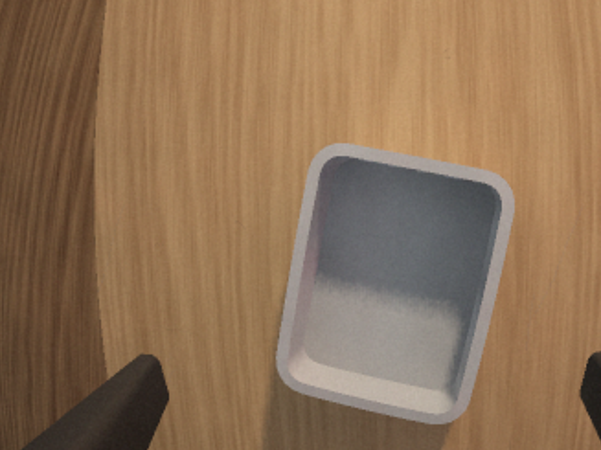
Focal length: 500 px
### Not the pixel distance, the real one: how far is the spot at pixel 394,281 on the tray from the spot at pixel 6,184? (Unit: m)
0.231 metres

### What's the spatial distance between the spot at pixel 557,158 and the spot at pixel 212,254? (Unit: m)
0.155 metres

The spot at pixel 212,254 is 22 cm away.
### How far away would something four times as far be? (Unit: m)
0.88 metres

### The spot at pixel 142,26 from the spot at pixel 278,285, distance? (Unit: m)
0.139 metres

